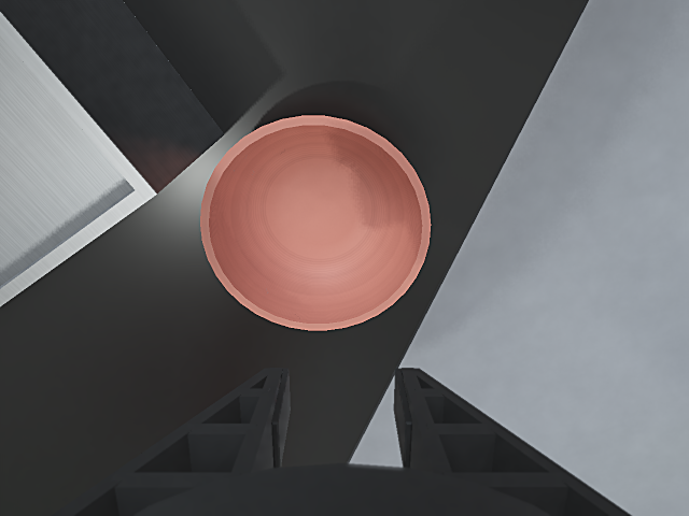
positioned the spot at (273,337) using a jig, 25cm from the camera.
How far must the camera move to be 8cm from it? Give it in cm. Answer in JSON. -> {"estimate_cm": 17}
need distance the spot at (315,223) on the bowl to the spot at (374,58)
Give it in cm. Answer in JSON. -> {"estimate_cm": 7.1}
